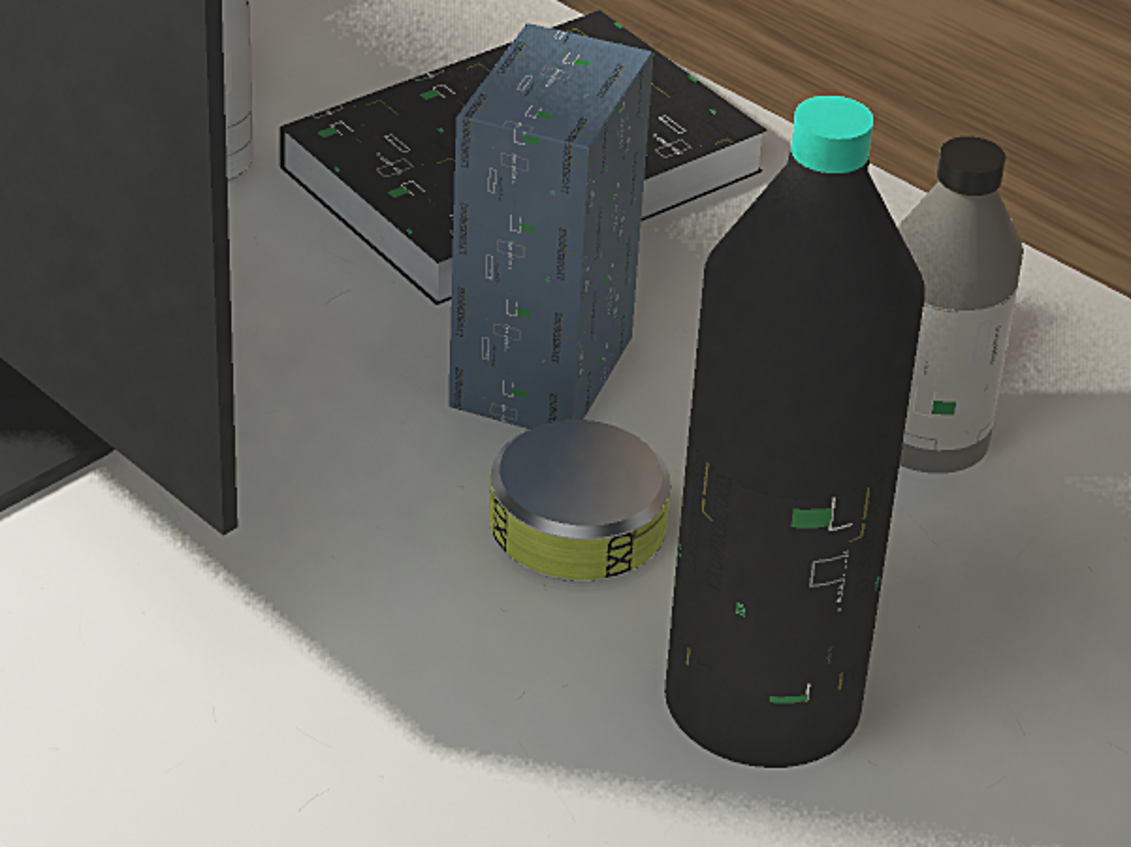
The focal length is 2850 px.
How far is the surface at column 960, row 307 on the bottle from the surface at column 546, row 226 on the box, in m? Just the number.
0.2

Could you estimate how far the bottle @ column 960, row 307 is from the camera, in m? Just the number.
1.34

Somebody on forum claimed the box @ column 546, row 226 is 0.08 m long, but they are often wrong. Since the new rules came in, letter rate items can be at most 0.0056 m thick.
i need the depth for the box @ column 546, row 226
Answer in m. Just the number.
1.35

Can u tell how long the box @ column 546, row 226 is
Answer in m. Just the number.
0.2

